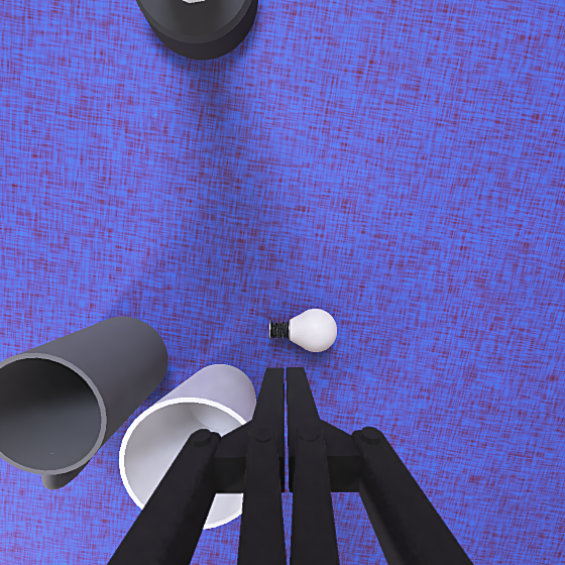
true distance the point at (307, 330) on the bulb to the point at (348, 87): 20 cm
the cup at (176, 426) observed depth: 22 cm
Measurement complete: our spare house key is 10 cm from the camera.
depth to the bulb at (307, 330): 20 cm
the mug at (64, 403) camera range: 21 cm
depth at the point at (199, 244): 23 cm
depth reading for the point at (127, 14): 21 cm
